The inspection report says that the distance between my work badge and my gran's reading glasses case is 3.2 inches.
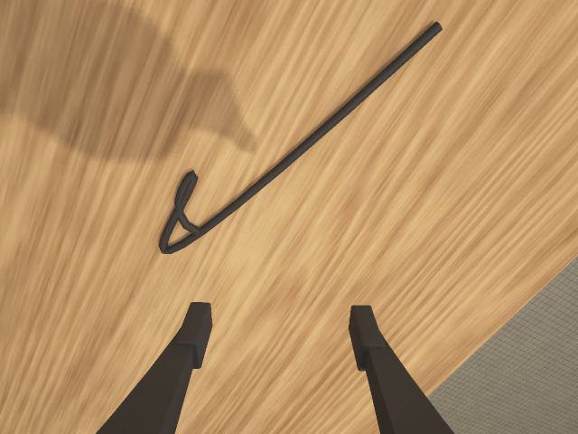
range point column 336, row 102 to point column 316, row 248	3.4 inches
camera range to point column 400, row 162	7.6 inches
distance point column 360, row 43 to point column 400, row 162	2.6 inches
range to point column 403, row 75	6.8 inches
